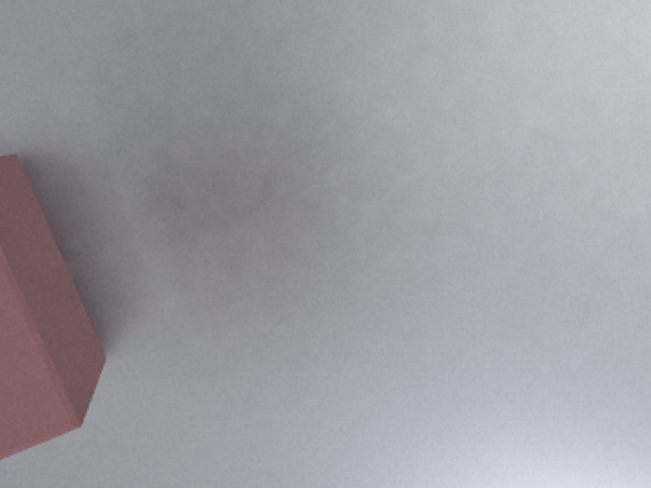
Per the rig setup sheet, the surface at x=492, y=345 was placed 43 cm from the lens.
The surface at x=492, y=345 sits 43 cm from the camera.
